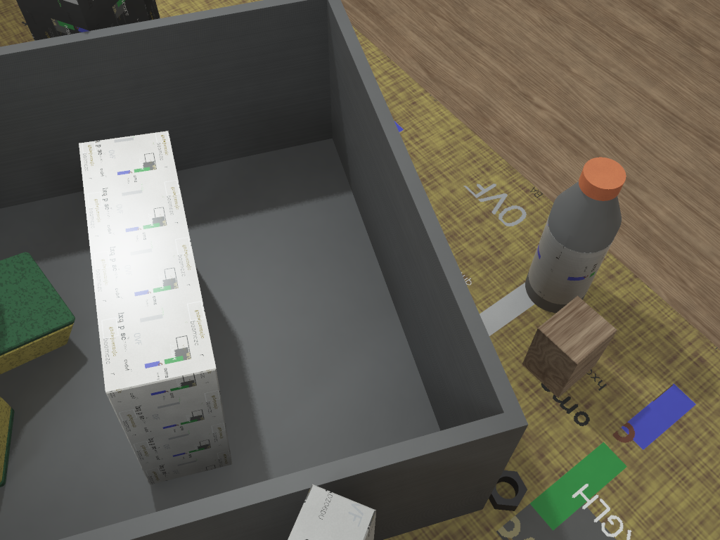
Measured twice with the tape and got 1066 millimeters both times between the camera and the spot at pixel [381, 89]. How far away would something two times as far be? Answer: 2132 millimeters.
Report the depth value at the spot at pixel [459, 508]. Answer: 696 millimeters.
